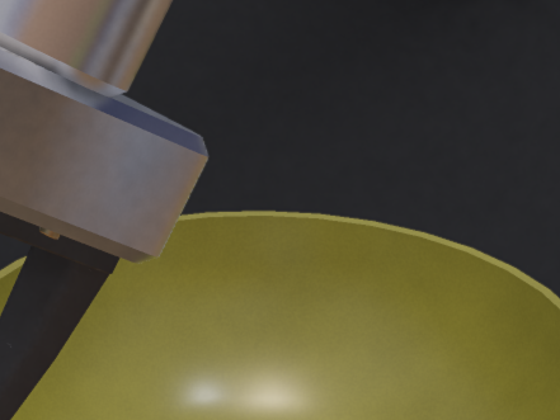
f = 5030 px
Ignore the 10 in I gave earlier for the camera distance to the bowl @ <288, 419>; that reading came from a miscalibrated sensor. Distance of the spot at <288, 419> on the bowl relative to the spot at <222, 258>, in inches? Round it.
Around 2 in, point to point.
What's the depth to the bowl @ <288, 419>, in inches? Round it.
The camera is 59 in from the bowl @ <288, 419>.
